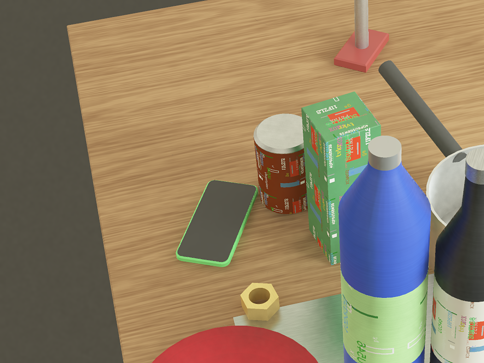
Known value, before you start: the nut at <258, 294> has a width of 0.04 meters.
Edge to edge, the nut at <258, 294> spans 0.04 meters.
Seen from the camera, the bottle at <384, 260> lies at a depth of 0.93 meters.
